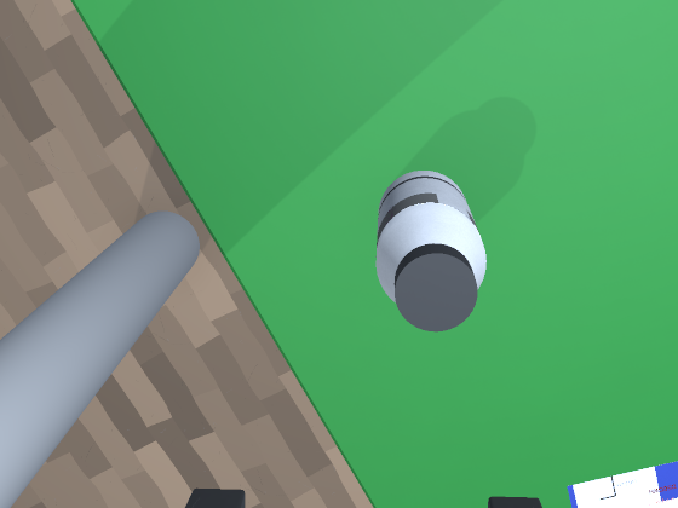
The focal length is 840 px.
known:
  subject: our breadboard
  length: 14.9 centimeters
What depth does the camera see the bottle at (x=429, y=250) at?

~30.1 centimeters

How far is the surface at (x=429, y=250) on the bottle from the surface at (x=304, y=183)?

~12.9 centimeters

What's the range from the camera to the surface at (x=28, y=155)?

~109.5 centimeters

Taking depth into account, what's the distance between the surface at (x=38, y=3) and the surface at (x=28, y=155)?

~18.8 centimeters

